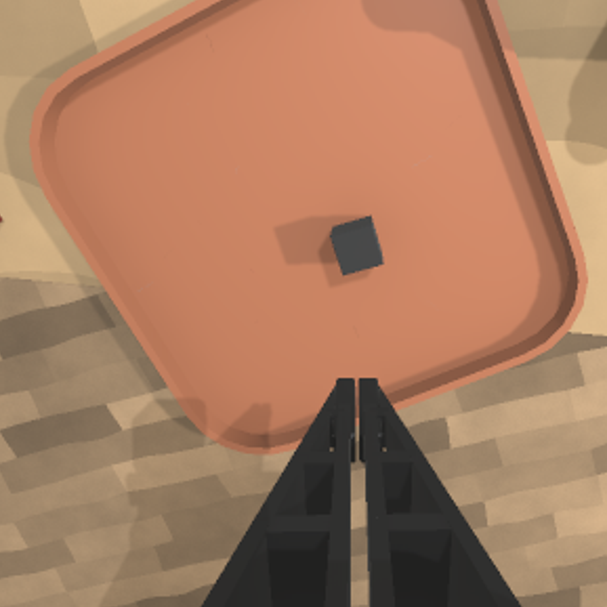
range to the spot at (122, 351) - 32 centimeters
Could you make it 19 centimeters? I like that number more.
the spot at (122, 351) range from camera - 32 centimeters
